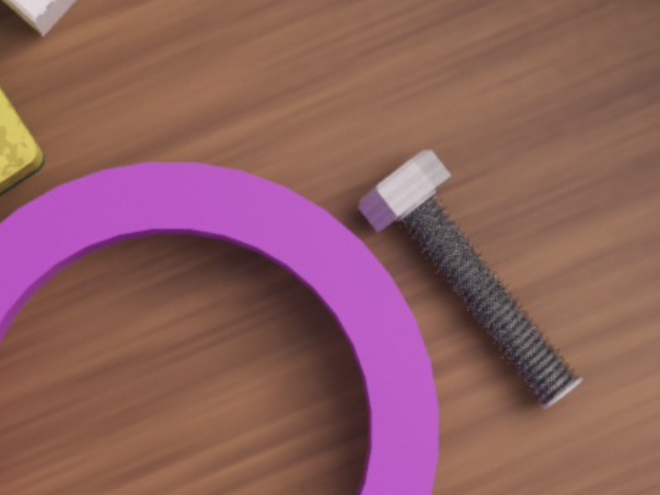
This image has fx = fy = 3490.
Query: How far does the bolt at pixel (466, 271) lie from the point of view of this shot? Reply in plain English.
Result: It's about 671 millimeters away.
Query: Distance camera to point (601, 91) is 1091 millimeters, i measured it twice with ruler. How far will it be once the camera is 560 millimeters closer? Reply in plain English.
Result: That would be 531 millimeters.
